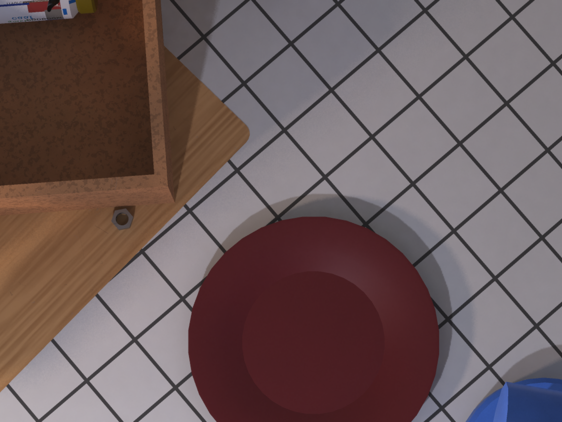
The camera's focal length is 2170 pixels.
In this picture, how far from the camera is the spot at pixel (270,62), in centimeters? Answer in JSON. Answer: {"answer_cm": 182}
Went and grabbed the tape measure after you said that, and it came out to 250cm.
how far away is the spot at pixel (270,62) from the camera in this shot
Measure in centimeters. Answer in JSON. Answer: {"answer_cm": 250}
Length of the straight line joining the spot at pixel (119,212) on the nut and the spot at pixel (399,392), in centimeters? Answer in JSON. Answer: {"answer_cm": 38}
